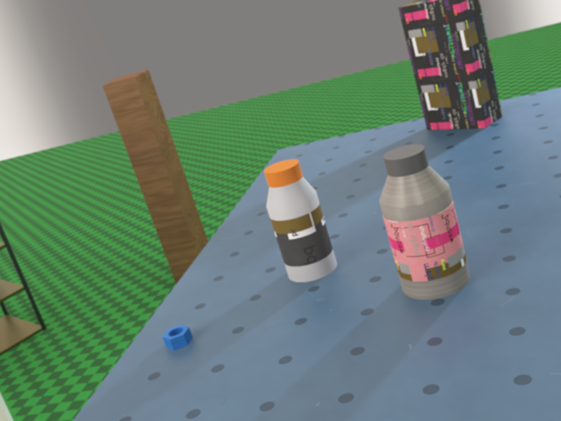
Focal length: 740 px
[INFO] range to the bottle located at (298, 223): 61 cm
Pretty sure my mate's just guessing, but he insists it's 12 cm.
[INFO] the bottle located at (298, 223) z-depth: 61 cm
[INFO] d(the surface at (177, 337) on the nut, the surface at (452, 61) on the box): 50 cm
